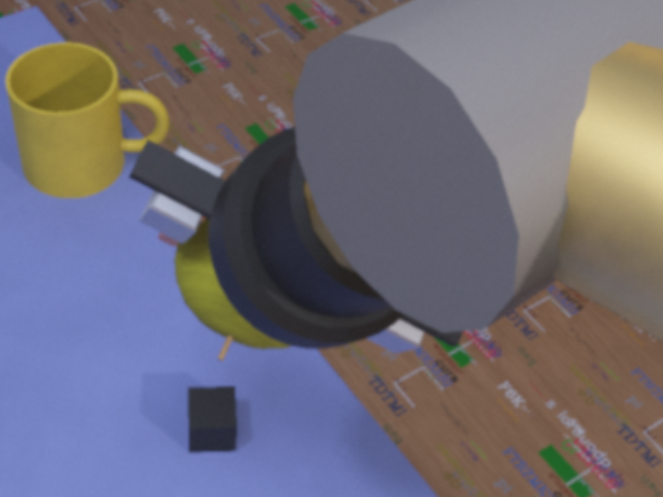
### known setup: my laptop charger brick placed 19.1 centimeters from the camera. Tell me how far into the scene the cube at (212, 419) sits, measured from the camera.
Approximately 64.5 centimeters

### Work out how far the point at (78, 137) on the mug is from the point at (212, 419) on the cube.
Approximately 24 centimeters

